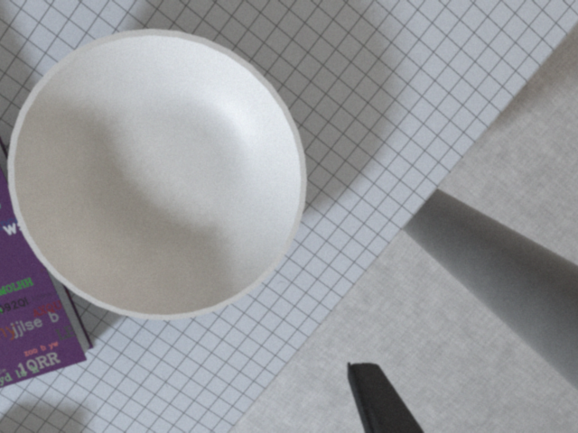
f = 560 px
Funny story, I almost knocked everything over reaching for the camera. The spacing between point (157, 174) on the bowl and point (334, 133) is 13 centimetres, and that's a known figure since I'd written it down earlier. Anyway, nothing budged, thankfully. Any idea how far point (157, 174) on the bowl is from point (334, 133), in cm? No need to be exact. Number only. 13
